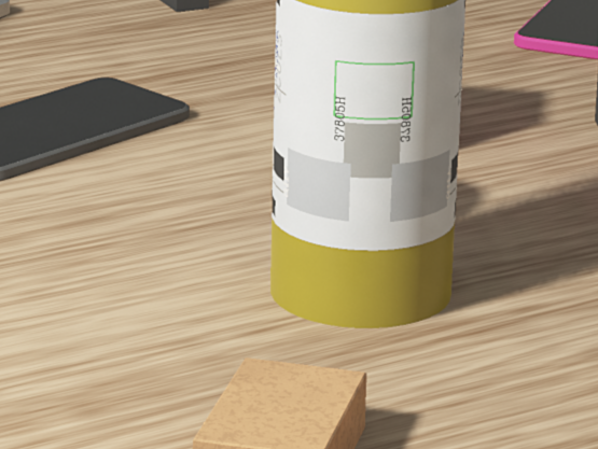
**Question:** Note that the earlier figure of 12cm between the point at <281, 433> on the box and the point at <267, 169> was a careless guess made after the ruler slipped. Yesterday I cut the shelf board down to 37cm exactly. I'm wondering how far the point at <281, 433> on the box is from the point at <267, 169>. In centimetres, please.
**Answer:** around 37.9 cm

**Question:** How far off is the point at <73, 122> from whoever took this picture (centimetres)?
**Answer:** around 153.5 cm

